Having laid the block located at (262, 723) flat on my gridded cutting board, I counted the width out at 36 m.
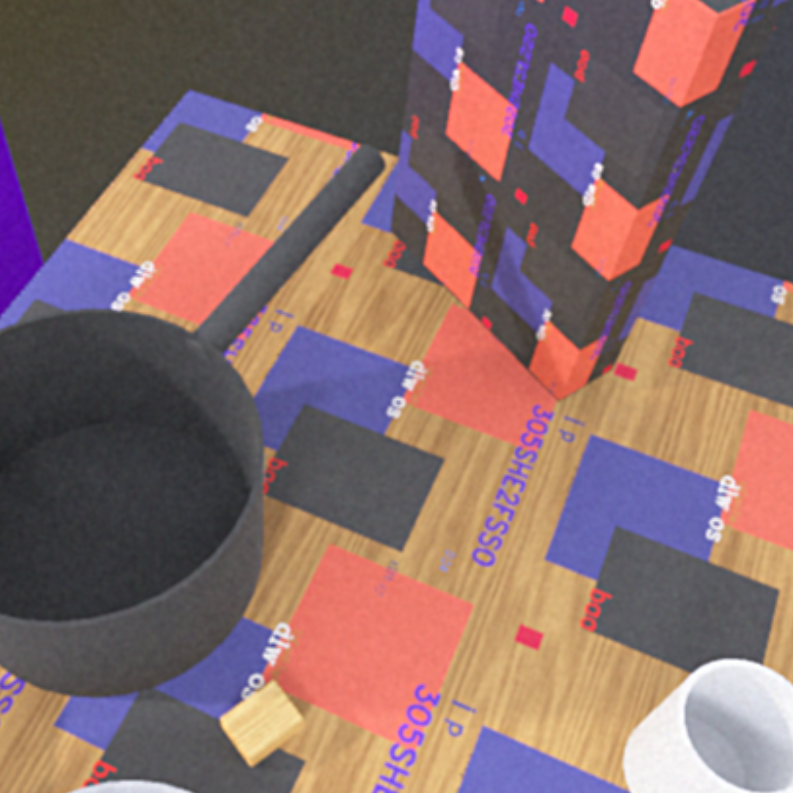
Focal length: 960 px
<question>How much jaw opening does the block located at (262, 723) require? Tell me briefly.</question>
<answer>I think there's been a mix-up: it looks like 36 millimeters, not 36 m.</answer>
